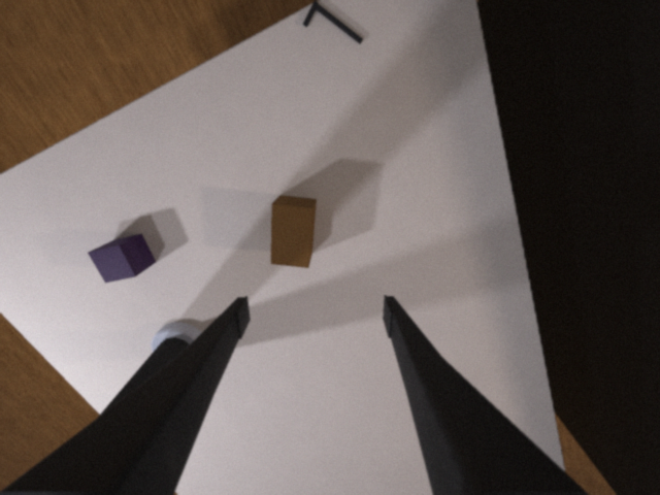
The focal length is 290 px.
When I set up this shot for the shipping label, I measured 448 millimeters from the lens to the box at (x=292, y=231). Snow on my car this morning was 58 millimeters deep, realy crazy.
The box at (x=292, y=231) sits 448 millimeters from the camera.
